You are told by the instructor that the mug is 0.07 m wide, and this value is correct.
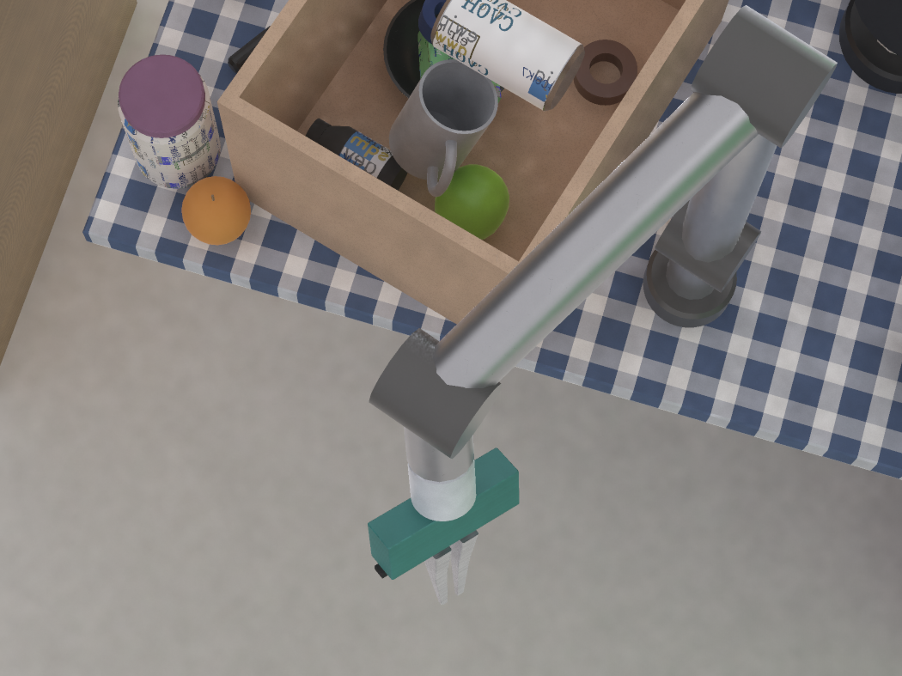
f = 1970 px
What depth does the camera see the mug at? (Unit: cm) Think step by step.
Actual size = 7.0 cm, as given
Edges: (407, 101), (473, 145)
Size in the image = √((473 - 407)² + (145 - 101)²) = 79 px
Depth = focal length · actual size / size in the image = 1970 · 7.0 / 79 = 174.6 cm
